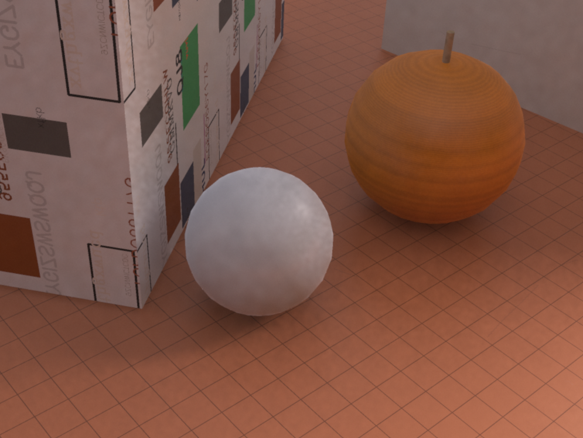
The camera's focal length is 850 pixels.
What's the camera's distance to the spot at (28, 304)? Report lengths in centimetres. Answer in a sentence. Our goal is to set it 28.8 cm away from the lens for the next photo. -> I'd say 25.3 cm.
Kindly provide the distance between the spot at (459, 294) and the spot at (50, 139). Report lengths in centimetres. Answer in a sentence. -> The distance is about 13 cm.
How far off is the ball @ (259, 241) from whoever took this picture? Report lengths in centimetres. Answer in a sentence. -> I'd estimate 22.5 cm.
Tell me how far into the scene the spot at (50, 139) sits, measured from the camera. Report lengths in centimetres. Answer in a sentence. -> That's 22.2 cm.
